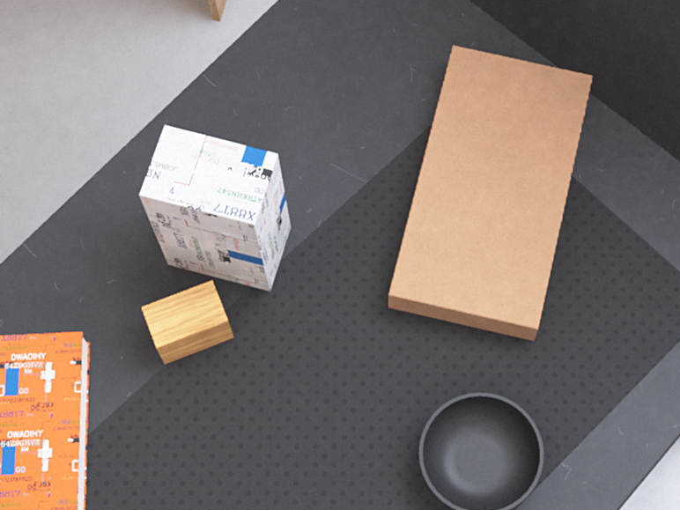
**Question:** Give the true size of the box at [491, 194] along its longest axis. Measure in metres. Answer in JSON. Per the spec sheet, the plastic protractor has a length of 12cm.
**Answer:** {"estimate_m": 0.25}

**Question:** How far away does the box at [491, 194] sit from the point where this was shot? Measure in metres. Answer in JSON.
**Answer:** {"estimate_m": 1.26}

